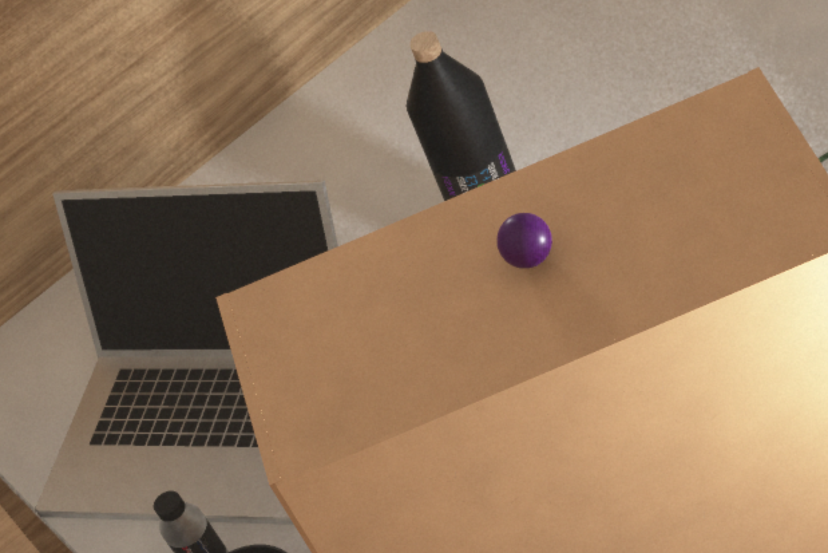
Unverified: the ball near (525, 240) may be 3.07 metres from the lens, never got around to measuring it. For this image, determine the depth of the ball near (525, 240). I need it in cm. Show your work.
True size ≈ 4.2 cm
Edges: (496, 241), (551, 241)
Size in the image = 551 − 496 = 55 px
Focal length ≈ 1880 px
Depth = focal length × true size / size in the image = 1880 × 4.2 / 55 = 143.6 cm
